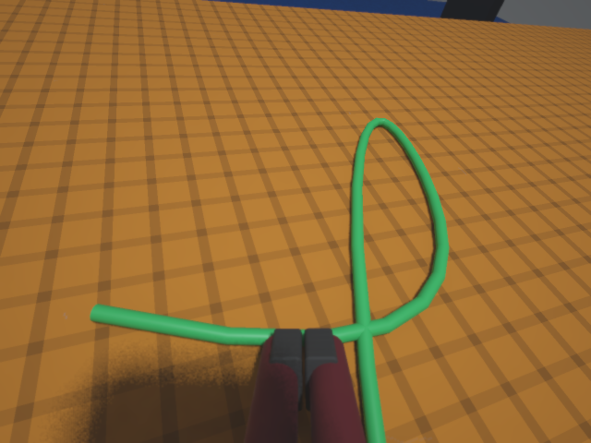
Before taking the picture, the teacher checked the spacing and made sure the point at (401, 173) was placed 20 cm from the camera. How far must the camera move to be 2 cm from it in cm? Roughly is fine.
18

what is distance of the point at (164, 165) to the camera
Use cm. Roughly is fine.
17

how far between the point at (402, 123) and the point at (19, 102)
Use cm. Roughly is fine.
25

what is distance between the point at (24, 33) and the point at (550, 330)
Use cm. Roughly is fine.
39

